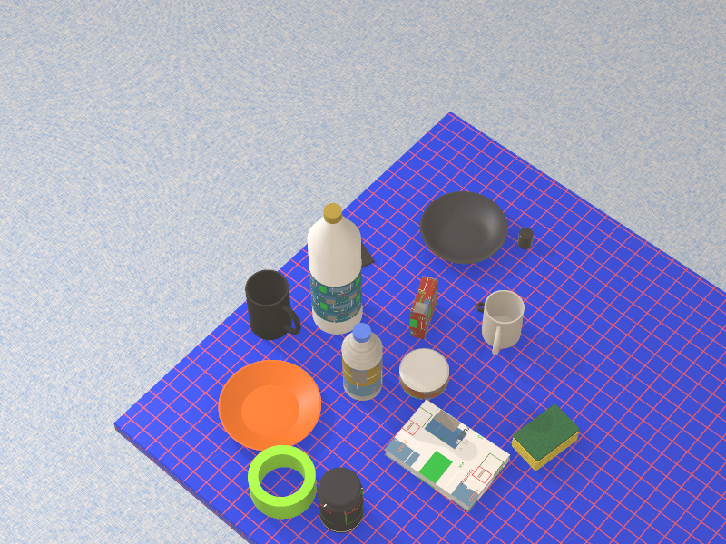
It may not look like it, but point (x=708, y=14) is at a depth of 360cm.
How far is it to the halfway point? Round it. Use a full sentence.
That comes to 180cm.
